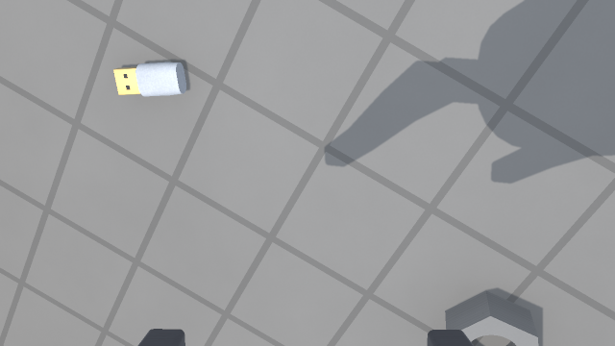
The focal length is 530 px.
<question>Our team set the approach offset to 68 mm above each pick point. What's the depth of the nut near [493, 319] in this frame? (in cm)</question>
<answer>approx. 23 cm</answer>
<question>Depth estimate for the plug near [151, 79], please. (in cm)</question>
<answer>approx. 23.6 cm</answer>
